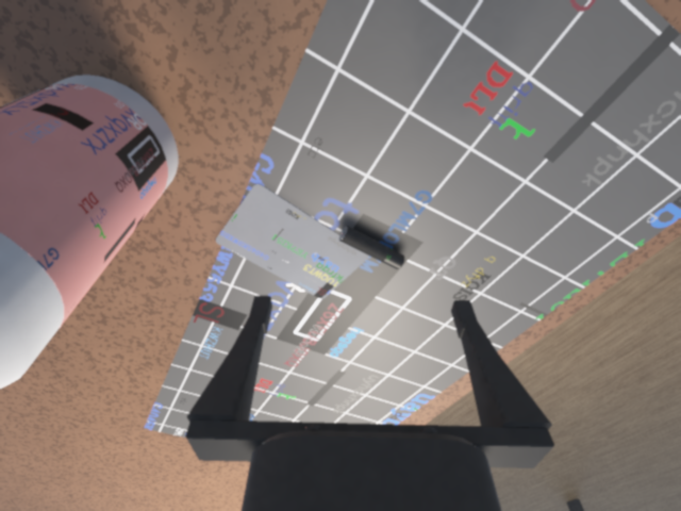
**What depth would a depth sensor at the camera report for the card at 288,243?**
Approximately 232 mm.

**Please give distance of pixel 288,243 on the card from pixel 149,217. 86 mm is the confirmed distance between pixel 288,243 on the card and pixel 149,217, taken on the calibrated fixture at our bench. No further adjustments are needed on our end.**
86 mm.

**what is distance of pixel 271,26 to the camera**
Approximately 158 mm.

